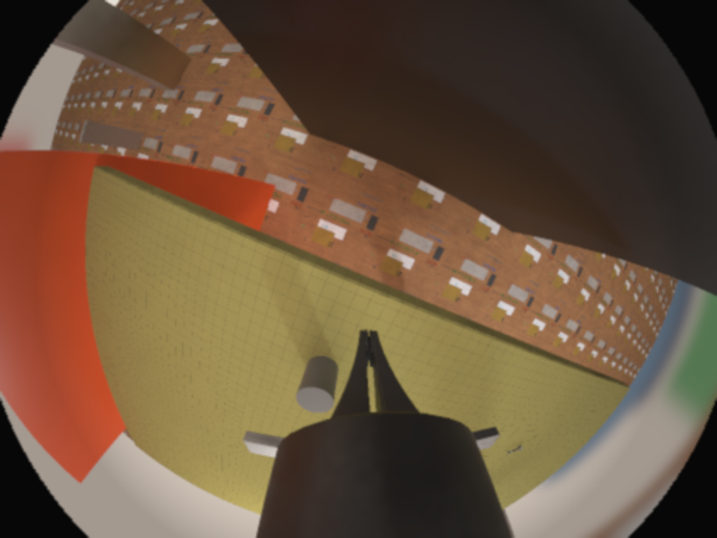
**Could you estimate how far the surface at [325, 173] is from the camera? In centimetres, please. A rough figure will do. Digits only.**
102

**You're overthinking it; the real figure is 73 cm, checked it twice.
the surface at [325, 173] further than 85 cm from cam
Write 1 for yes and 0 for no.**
0

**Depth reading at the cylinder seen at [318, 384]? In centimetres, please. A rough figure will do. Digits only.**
11

